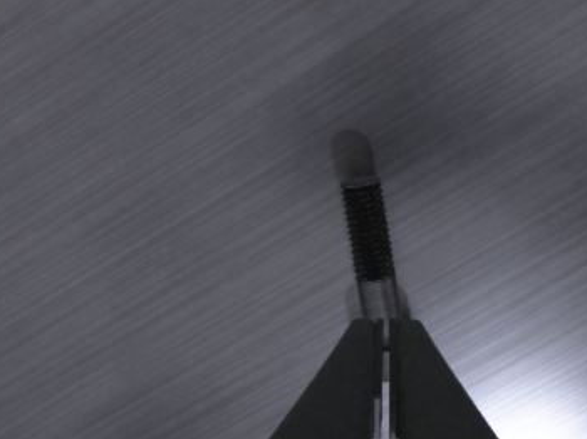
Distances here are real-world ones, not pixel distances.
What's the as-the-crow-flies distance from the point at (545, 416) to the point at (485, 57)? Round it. 11 centimetres
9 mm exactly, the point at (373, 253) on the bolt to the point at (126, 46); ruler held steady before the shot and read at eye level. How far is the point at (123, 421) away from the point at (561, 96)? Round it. 17 centimetres
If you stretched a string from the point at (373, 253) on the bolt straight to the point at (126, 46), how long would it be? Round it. Roughly 9 centimetres. The 9 mm figure must have the wrong number or unit.
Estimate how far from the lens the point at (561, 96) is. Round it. 19 centimetres
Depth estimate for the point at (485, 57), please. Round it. 19 centimetres
